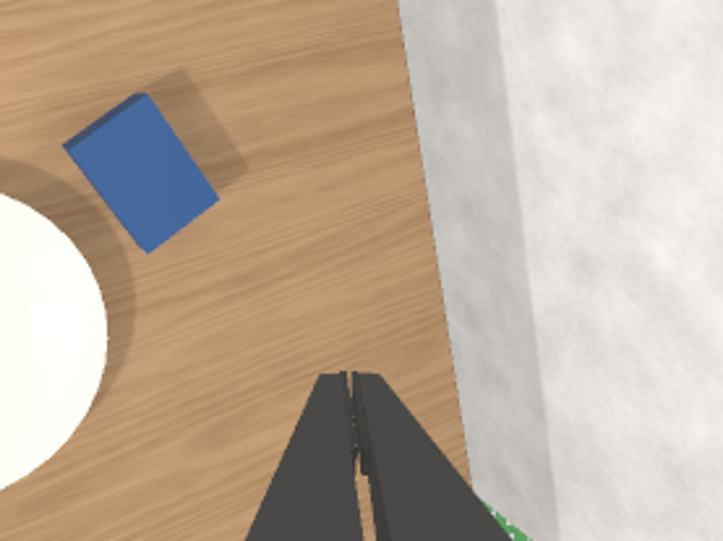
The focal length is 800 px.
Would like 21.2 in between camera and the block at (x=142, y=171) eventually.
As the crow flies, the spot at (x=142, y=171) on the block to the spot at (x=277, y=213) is 3.9 in.
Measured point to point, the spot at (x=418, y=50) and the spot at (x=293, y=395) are 18.9 in apart.
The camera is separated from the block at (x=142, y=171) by 16.1 in.
